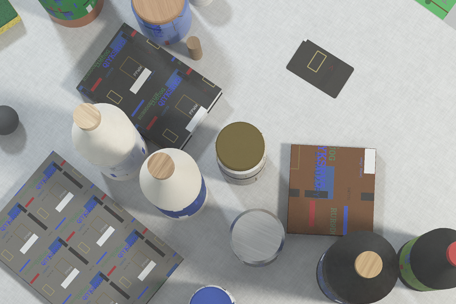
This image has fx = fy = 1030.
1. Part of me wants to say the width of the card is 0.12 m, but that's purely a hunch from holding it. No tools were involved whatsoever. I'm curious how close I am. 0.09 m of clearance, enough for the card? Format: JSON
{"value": true}
